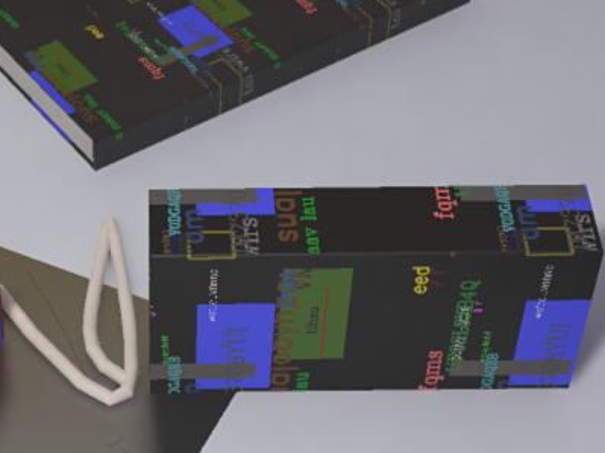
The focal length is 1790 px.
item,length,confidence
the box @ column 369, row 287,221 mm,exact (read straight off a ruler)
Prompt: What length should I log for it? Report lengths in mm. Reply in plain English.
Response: The overall length of the box @ column 369, row 287 works out to 221 mm.

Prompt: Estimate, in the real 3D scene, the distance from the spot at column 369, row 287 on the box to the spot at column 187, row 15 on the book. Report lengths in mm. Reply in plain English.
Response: Straight-line distance, the spot at column 369, row 287 on the box to the spot at column 187, row 15 on the book: 308 mm.

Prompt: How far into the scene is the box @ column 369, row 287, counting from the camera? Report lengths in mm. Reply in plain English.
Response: In camera coordinates, the box @ column 369, row 287 has a depth of 889 mm.

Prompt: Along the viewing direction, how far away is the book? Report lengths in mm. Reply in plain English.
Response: The distance from the camera to the book is 1131 mm.

